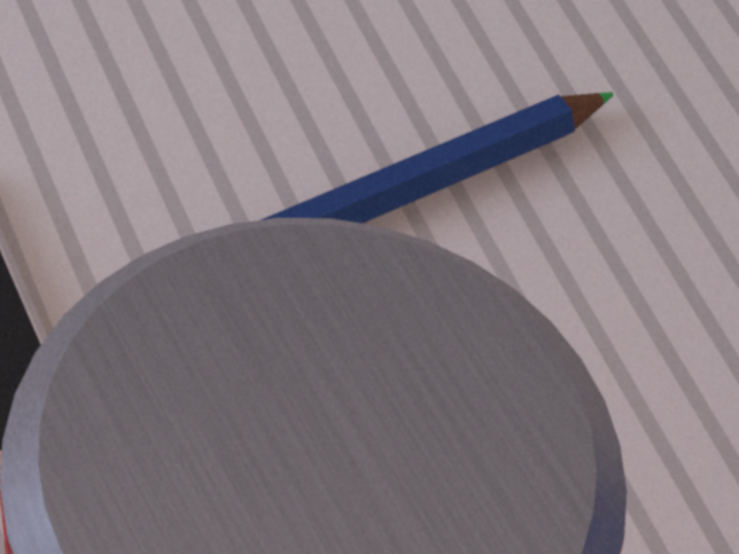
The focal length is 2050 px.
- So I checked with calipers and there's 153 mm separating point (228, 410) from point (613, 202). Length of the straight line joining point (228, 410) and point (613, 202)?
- 153 mm
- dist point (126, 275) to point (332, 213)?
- 121 mm
